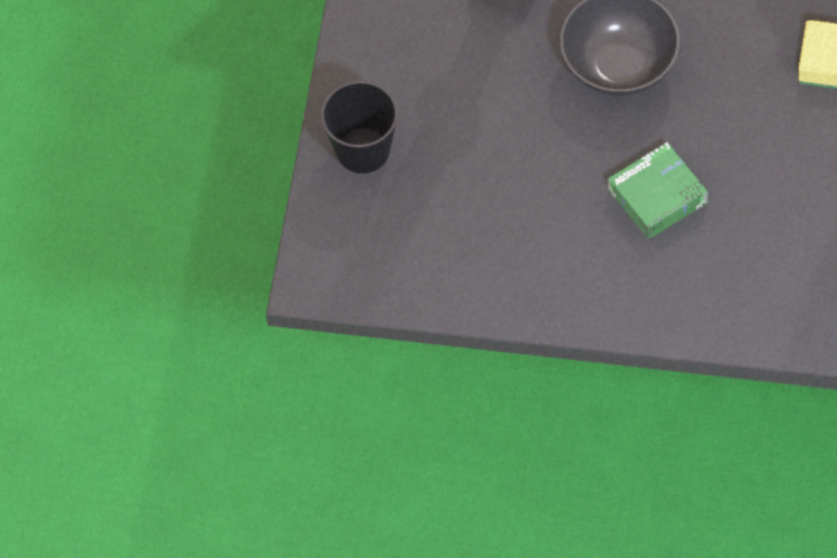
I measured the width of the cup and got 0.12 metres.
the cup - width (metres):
0.12
